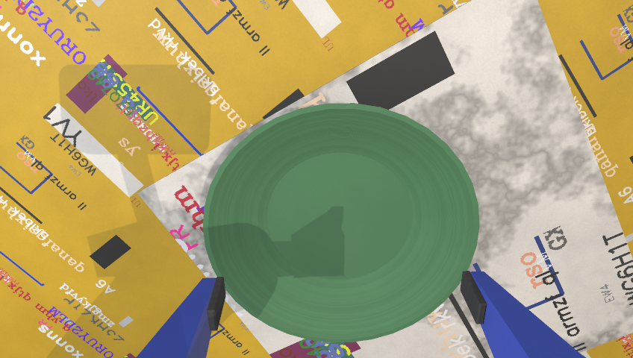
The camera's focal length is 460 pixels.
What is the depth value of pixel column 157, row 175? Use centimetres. 28.5 centimeters
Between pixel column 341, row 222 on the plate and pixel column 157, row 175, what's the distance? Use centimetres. 11.8 centimeters
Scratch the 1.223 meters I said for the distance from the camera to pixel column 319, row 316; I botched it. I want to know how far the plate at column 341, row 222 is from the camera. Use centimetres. 29.1 centimeters
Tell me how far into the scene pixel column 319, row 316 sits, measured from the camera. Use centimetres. 30.6 centimeters
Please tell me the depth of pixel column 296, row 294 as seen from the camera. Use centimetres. 30.5 centimeters
